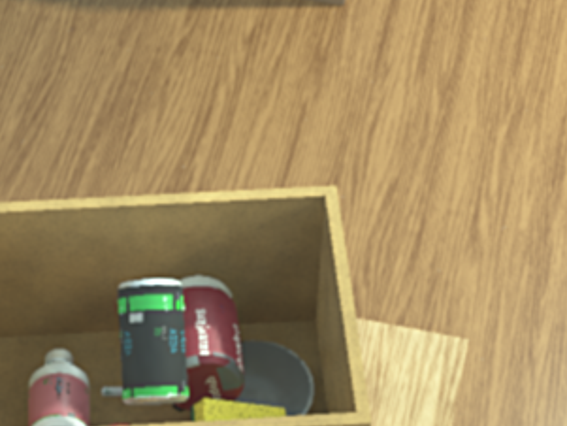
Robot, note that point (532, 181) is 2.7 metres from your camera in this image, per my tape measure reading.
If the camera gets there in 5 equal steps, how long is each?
Going by the figure you gave, it's 0.54 metres.
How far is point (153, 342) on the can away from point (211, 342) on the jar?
Straight line: 0.07 metres.
